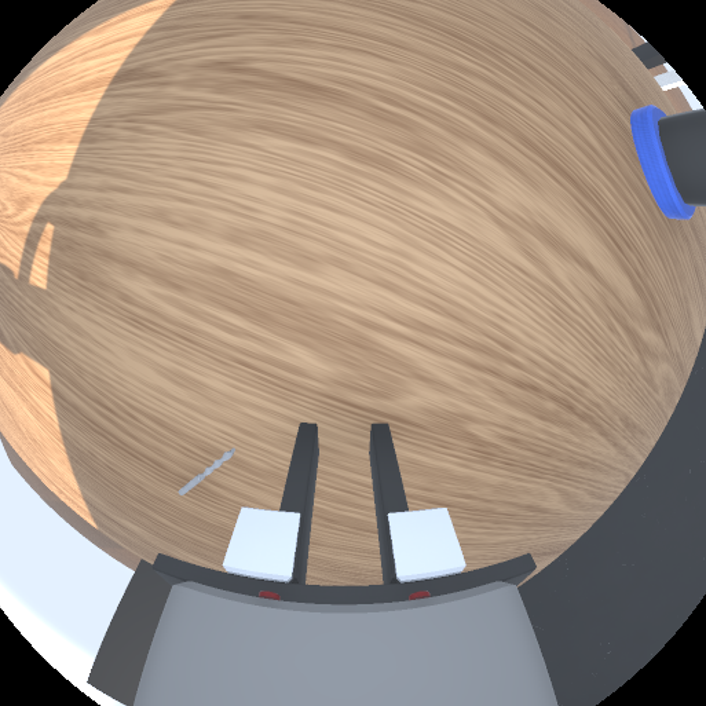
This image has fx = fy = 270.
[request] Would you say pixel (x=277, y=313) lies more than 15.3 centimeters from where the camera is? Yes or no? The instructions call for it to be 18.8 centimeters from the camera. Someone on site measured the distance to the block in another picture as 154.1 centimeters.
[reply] No.
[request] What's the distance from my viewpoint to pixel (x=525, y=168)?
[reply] ~8.1 centimeters.
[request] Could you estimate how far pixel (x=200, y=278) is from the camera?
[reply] ~9.4 centimeters.
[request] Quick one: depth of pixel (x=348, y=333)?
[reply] ~10.4 centimeters.
